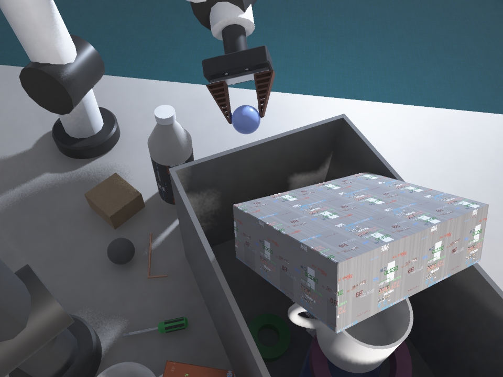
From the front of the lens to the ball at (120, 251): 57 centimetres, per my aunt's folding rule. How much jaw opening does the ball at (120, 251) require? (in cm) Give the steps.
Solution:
Distance from the camera ≈ 57.0 cm (from the question)
Edge pixels: (107, 251), (134, 251)
Size in pixels = 134 - 107 = 27 px
Focal length ≈ 400 px
Real size = distance from the camera · size in pixels / focal length = 57.0 · 27 / 400 = 3.8 cm
